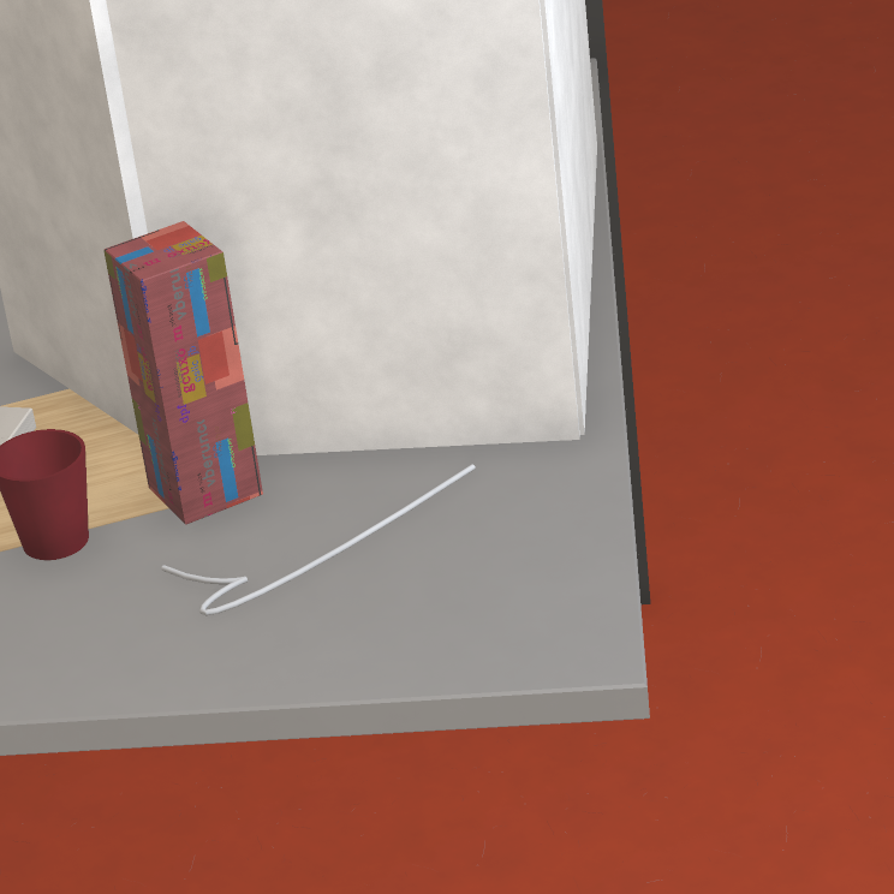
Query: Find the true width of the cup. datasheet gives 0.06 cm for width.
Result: It looks closer to 0.06 metres, so I'd double-check that 0.06 cm.
